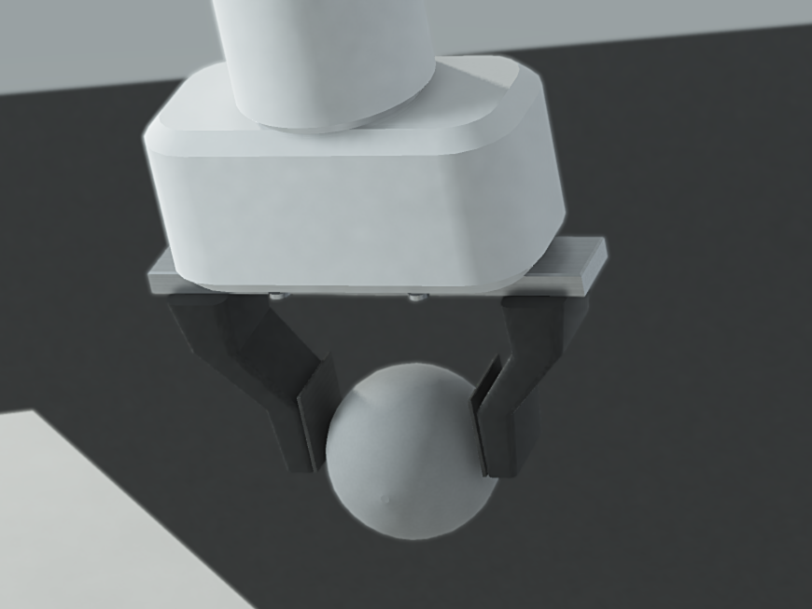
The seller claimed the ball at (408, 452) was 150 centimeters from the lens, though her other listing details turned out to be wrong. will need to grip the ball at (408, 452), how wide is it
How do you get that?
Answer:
Distance from the camera: about 90.9 cm
Opposite edges: (328, 473), (473, 436)
Span in pixels = sqrt((473 - 328)^2 + (473 - 436)^2) = 150 px
Focal length: about 3920 px
Actual span = distance from the camera * span in pixels / focal length = 90.9 * 150 / 3920 = 3.5 cm
